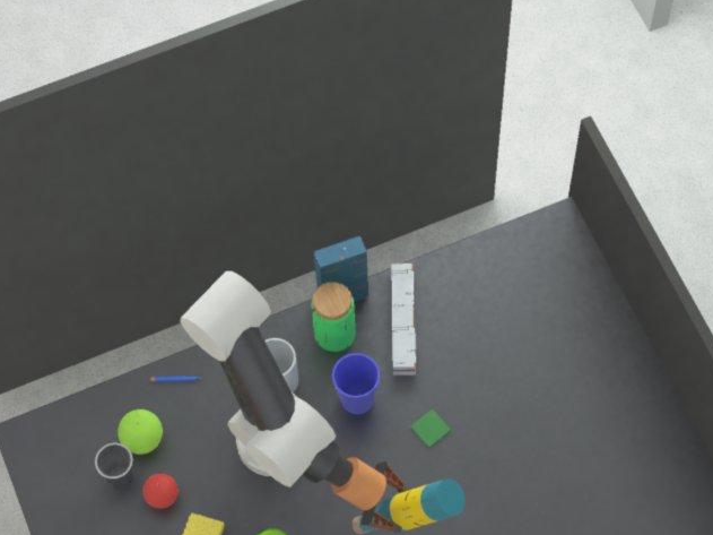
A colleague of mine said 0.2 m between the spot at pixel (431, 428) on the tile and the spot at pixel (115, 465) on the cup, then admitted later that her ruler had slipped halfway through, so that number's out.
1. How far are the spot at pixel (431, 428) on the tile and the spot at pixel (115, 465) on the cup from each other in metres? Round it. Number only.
0.6
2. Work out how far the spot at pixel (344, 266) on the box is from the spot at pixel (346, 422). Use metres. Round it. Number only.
0.3
